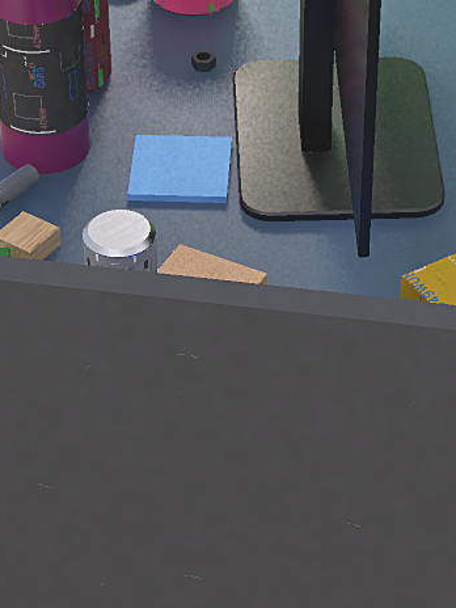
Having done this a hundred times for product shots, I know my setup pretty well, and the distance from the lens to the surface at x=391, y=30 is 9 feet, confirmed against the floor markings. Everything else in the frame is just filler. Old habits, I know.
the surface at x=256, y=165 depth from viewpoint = 8 feet.
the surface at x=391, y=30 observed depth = 9 feet.
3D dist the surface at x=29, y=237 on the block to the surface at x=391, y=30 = 2 feet.
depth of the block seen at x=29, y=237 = 8 feet.
